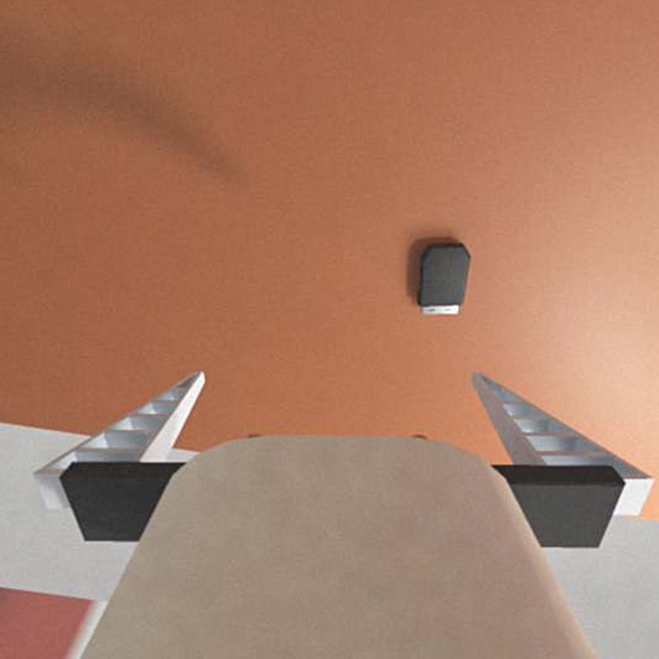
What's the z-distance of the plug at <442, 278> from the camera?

22 centimetres

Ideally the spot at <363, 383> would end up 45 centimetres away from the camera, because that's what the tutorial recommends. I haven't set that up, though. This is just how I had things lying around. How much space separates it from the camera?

29 centimetres

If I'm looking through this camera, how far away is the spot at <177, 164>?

19.9 centimetres

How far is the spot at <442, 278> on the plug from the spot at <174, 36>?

17.1 centimetres

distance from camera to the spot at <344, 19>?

15.8 centimetres

